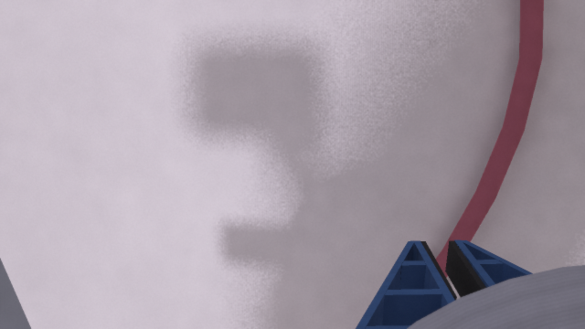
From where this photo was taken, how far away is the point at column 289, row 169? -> 166 millimeters
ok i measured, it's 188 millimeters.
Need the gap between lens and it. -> 188 millimeters
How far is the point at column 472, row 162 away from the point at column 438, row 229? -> 32 millimeters
